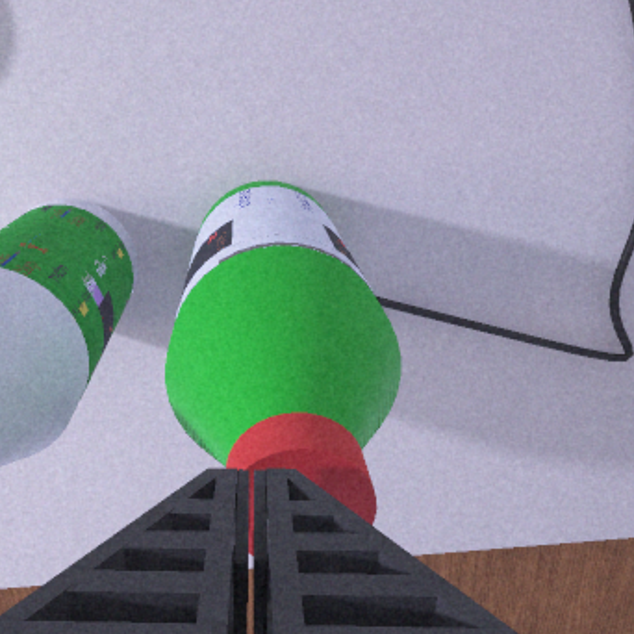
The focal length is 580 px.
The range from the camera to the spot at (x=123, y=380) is 11.6 inches.
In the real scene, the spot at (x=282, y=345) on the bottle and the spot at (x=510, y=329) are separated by 8 inches, point to point.
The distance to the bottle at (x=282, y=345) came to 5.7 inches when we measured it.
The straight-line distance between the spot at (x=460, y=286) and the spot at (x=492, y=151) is 2.6 inches.
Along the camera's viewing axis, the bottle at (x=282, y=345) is 5.7 inches out.
